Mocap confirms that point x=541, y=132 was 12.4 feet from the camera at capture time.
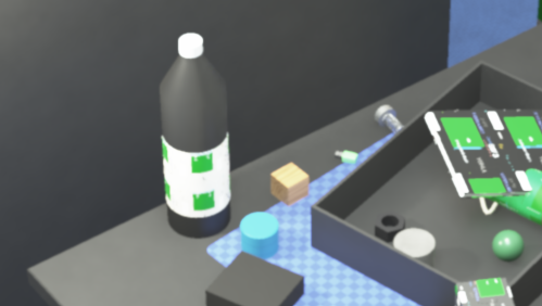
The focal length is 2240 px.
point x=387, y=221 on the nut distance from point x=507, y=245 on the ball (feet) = 0.7
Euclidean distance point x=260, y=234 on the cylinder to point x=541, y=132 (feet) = 1.7
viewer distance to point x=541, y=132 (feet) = 12.4
